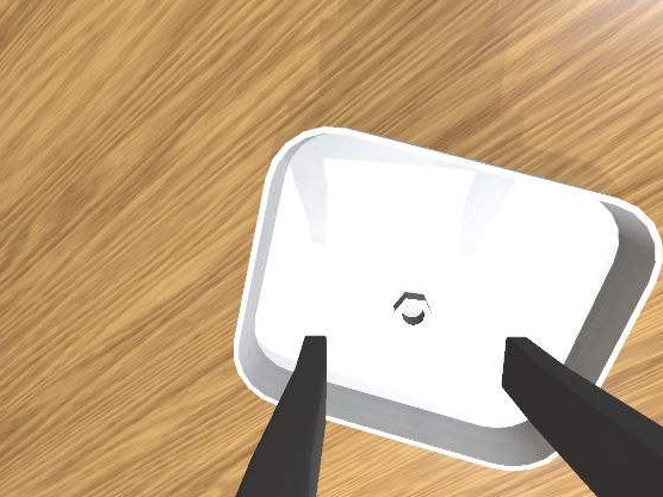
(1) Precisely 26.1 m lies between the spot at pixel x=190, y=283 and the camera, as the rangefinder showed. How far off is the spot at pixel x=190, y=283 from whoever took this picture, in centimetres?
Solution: That 26.1 m doesn't fit this picture. I'd estimate 26.1 cm.
